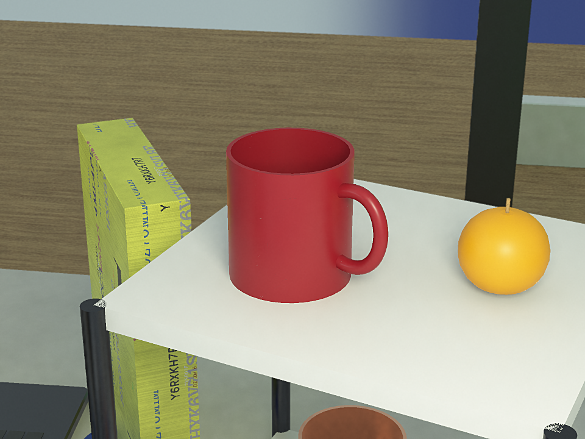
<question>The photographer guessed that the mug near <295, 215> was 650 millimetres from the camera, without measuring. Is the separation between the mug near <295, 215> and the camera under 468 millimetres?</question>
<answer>no</answer>
